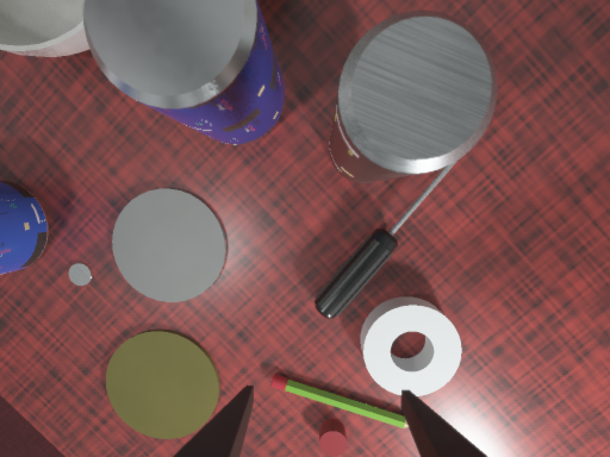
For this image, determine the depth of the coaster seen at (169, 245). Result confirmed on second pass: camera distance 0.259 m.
0.259 m
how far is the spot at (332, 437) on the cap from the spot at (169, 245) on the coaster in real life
0.21 m
